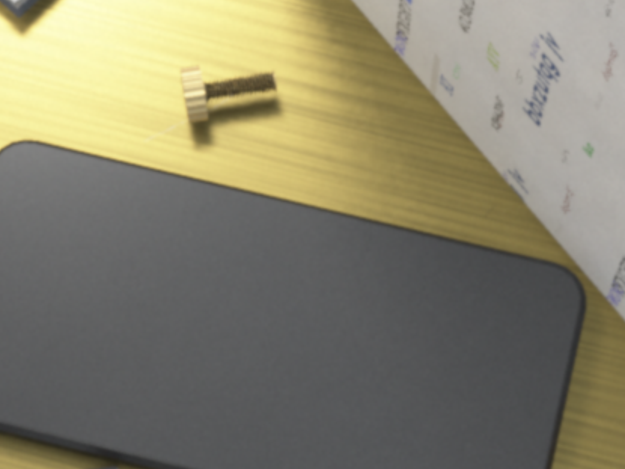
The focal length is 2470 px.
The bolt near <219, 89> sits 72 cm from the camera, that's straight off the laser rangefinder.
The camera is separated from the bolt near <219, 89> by 72 cm.
